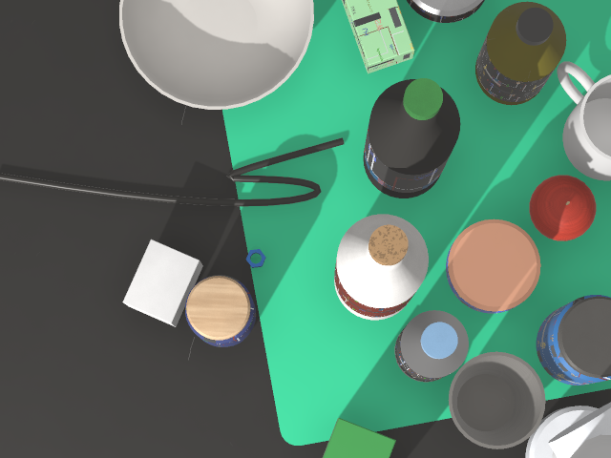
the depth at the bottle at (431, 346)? 1.46 meters
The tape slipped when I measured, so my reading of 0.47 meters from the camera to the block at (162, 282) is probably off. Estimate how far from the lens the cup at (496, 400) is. 1.63 meters
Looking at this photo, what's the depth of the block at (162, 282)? 1.59 meters
